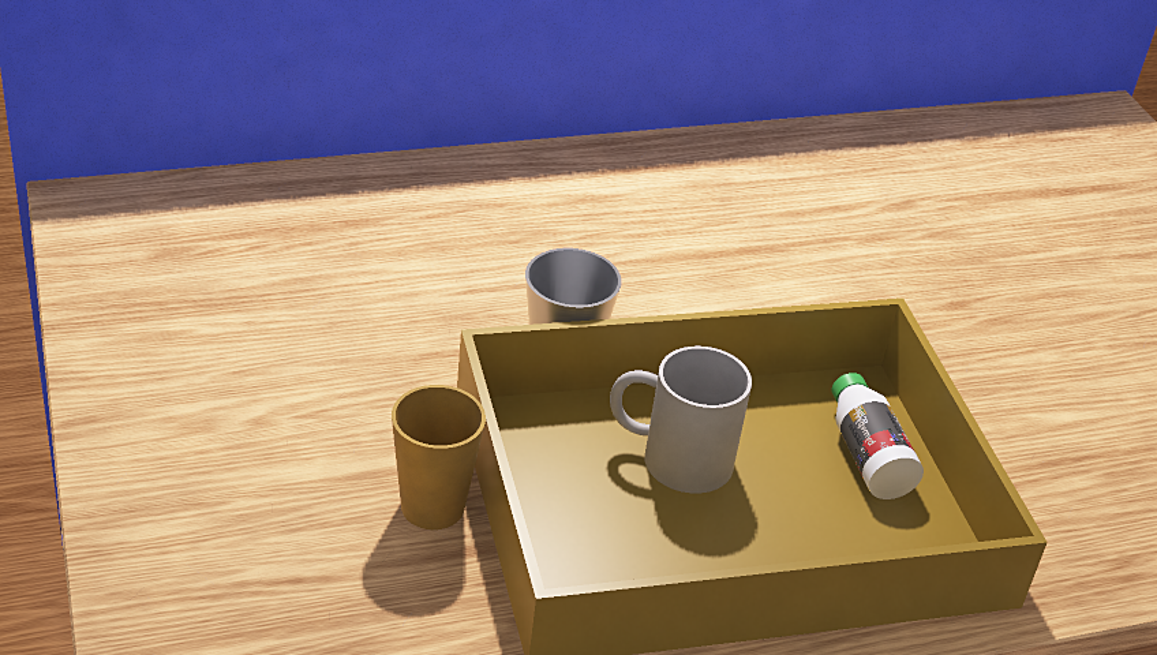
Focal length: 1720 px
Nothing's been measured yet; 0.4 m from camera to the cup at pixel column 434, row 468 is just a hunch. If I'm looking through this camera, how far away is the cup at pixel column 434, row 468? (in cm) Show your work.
Real span ≈ 11.3 cm
Edges: (438, 385), (438, 528)
Span in the image = 528 - 385 = 143 px
Depth = focal length · real span / span in the image = 1720 · 11.3 / 143 = 135.9 cm
